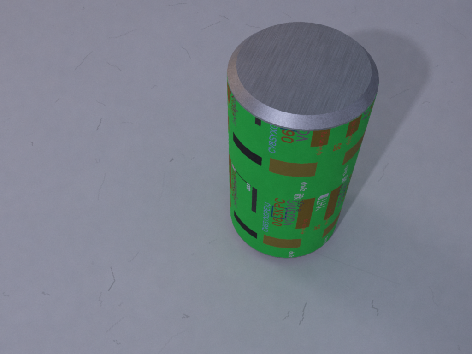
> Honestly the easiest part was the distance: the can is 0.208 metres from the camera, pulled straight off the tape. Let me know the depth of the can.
0.208 metres
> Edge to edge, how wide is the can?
0.063 metres
